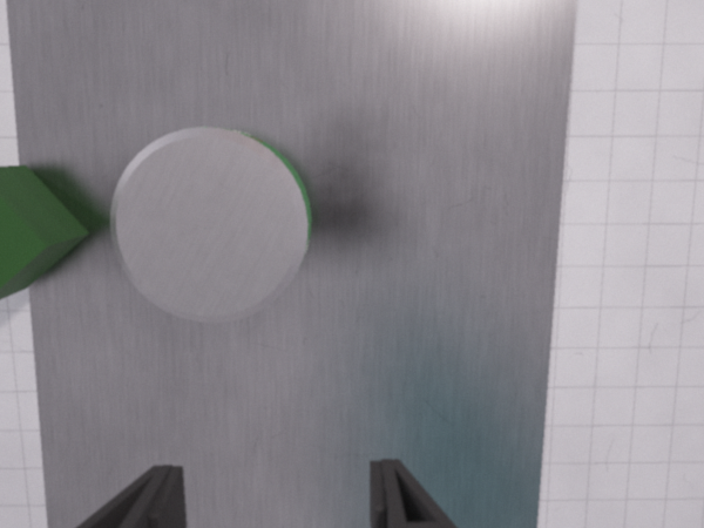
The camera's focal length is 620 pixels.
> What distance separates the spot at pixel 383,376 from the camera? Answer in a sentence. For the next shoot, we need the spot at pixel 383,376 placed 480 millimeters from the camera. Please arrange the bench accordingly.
The spot at pixel 383,376 is at a depth of 312 millimeters.
